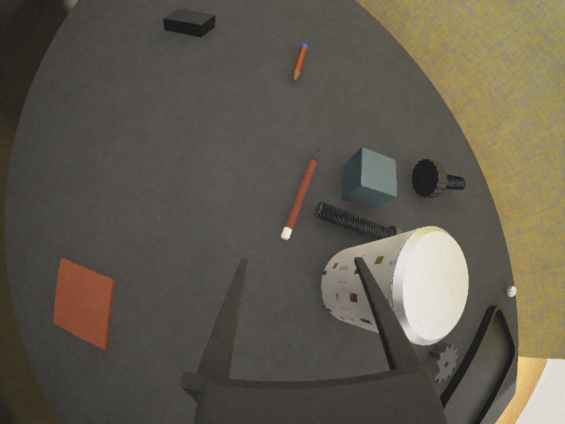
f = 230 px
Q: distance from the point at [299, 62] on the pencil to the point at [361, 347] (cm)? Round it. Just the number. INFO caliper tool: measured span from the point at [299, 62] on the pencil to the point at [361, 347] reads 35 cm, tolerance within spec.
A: 35
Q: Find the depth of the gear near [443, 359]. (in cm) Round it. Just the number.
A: 19
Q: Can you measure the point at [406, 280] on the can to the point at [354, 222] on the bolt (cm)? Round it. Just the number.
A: 11
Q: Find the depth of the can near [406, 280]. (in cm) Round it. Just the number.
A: 10
